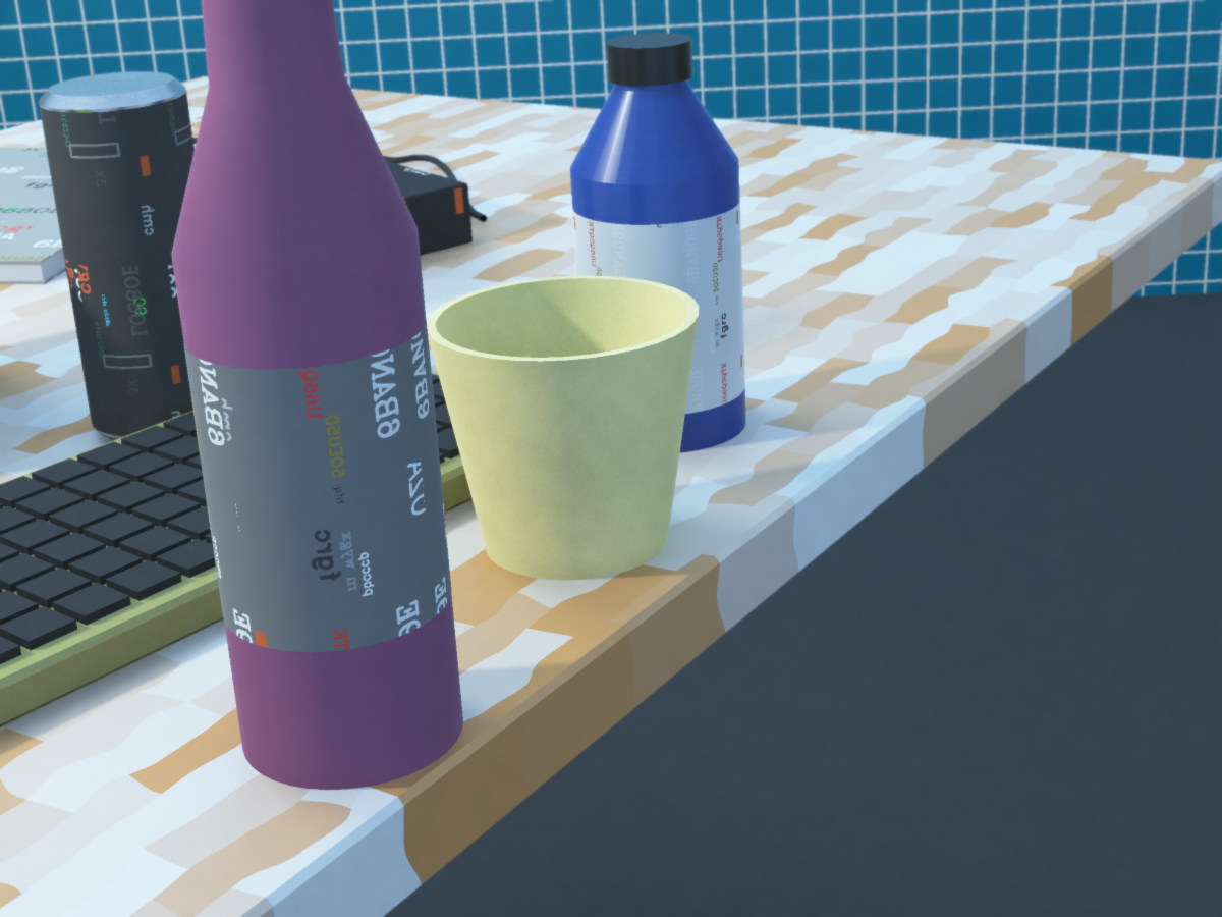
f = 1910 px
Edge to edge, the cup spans 0.07 m.
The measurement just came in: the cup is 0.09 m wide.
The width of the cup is 0.09 m.
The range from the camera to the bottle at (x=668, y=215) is 0.83 m.
